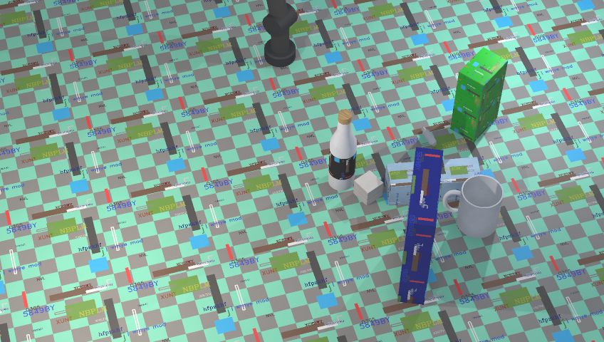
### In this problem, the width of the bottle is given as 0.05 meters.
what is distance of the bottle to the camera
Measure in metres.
2.6

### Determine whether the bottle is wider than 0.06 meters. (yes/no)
no

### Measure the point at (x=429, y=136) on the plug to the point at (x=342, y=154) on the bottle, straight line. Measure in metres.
0.24

